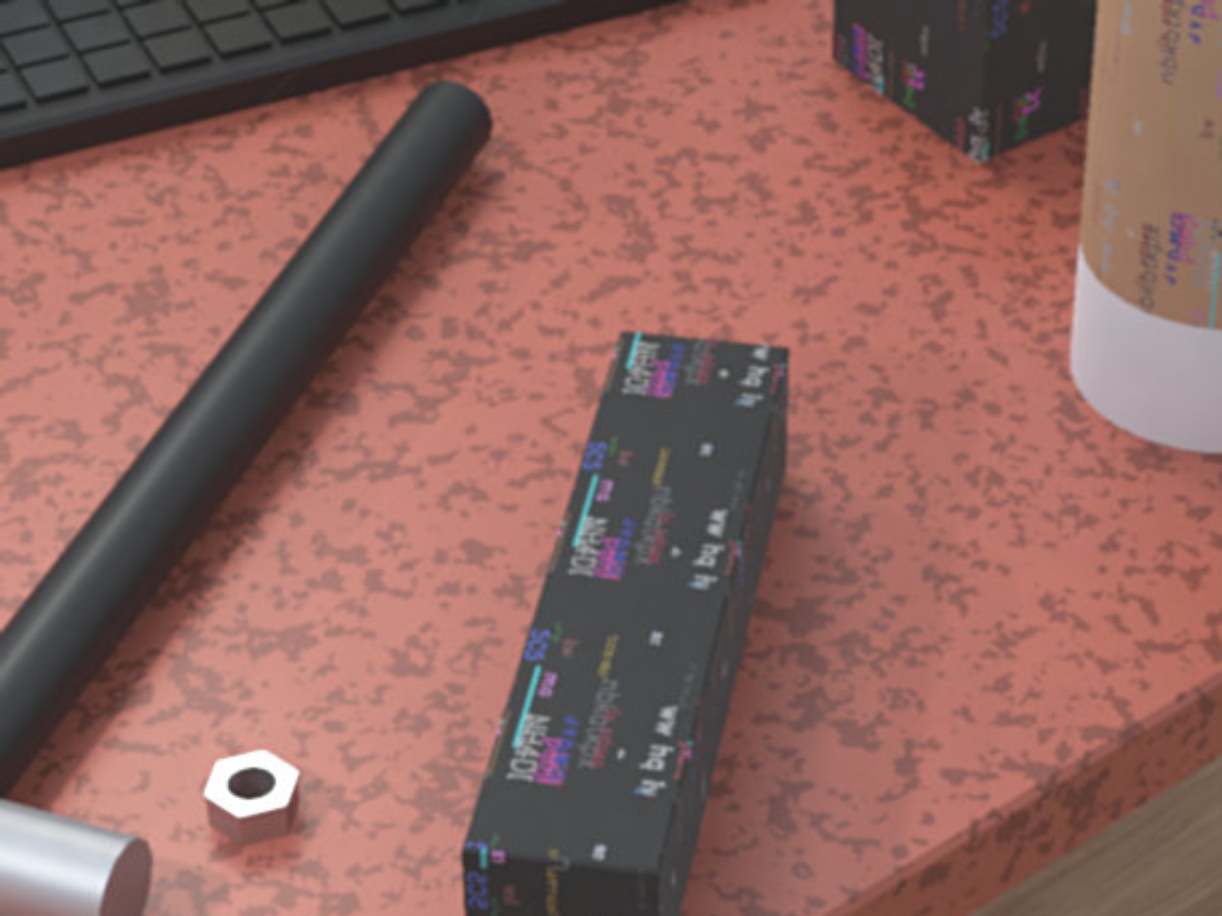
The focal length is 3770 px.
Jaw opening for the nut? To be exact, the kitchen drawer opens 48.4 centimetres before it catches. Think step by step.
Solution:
Distance ≈ 87.9 cm
Edge pixels: (208, 810), (298, 787)
Apparent size = sqrt((298 - 208)^2 + (810 - 787)^2) = 93 px
Physical size = distance * apparent size / focal length = 87.9 * 93 / 3770 = 2.2 cm
